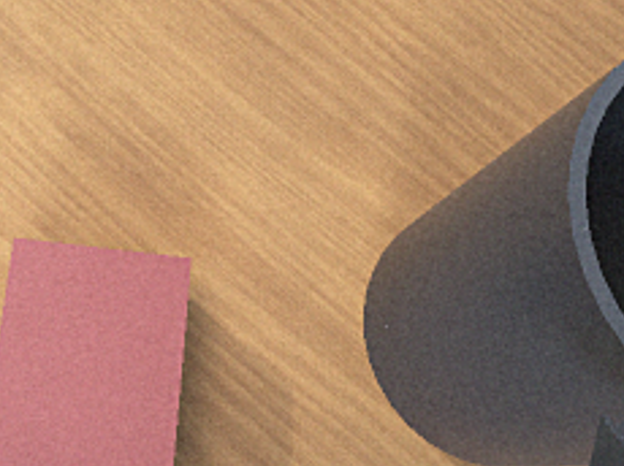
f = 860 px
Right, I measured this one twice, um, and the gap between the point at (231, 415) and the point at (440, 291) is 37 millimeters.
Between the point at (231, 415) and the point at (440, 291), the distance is 37 millimeters.
